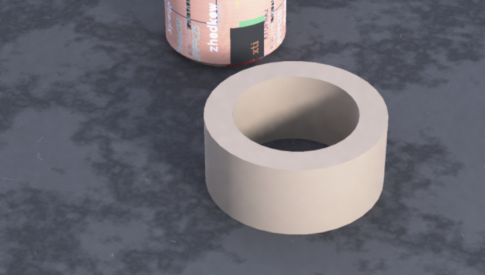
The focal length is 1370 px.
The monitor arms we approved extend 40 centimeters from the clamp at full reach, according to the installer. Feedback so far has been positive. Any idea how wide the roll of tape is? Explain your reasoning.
Depth ≈ 81.0 cm
Edges: (205, 147), (385, 147)
Size in pixels = 385 − 205 = 180 px
Real size = depth × size in pixels ÷ focal length = 81.0 × 180 ÷ 1370 = 10.6 cm
